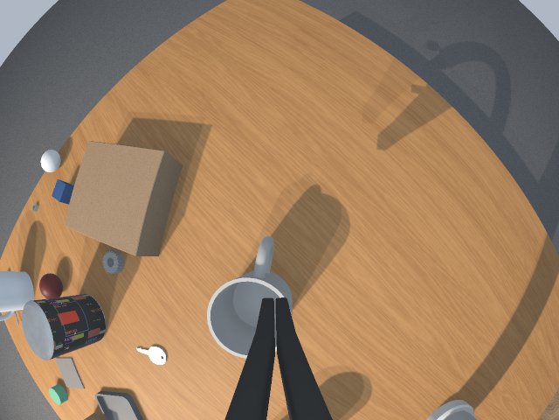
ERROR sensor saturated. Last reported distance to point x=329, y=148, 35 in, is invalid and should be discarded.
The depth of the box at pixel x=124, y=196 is 10 in.
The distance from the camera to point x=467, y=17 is 45 in.
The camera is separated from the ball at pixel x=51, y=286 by 10 in.
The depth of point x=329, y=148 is 12 in.
